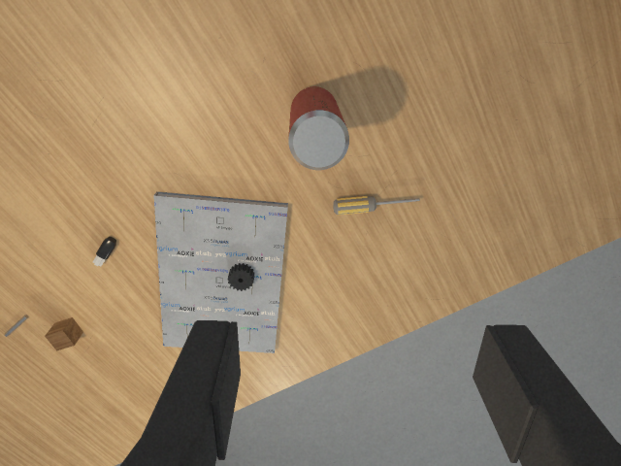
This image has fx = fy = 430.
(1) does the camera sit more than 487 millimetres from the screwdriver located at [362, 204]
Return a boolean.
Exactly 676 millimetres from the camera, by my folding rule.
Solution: True
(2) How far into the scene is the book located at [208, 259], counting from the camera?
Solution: Roughly 723 millimetres
